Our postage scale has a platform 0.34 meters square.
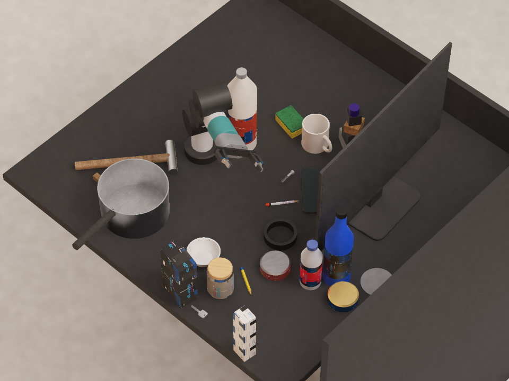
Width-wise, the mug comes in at 0.08 meters.
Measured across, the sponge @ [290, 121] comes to 0.06 meters.
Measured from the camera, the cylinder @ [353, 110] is 4.75 meters away.
